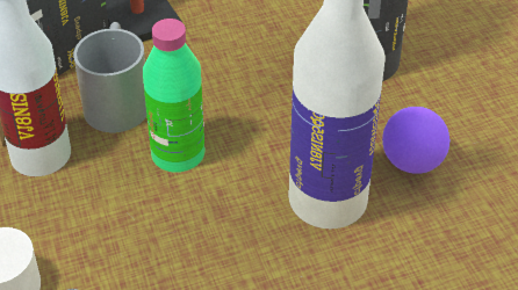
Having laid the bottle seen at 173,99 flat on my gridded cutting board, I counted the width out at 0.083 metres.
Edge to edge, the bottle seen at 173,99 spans 0.083 metres.
